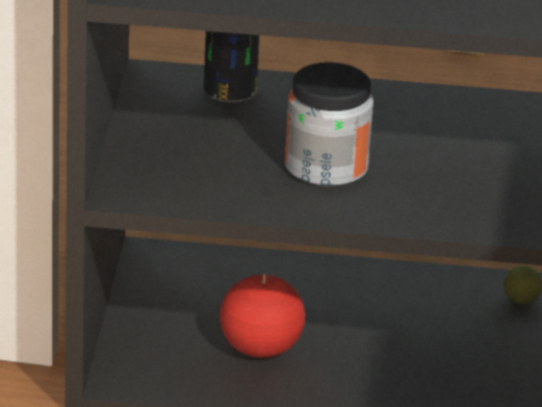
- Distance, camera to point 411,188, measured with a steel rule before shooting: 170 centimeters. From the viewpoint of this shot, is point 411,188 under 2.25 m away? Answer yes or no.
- Yes
